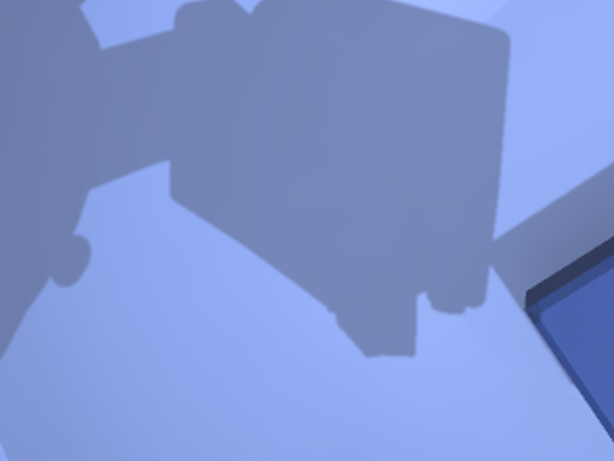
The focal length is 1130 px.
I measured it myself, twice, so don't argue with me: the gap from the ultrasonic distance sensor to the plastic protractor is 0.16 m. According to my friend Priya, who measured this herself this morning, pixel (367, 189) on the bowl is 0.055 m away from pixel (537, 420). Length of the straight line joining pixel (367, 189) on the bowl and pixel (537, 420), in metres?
0.055 m.
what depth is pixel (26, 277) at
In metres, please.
0.177 m.
